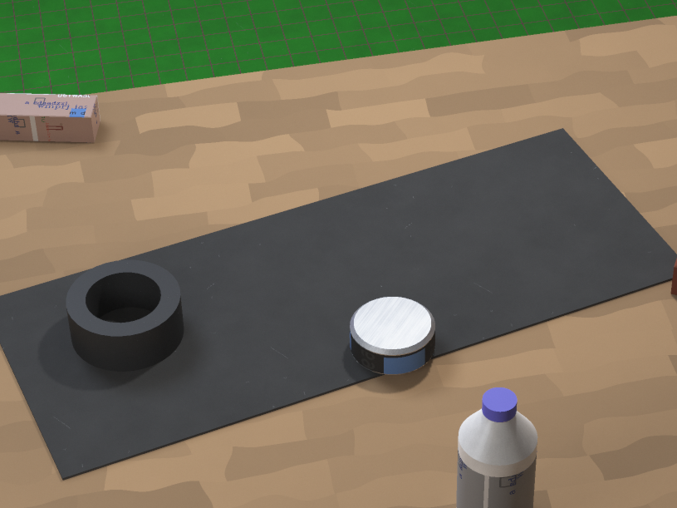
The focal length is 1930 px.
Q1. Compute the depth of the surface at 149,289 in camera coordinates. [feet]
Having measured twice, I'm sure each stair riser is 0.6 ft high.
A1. 6.4 ft.

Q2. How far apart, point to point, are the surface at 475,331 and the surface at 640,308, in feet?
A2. 0.6 ft.

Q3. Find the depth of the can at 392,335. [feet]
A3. 6.2 ft.

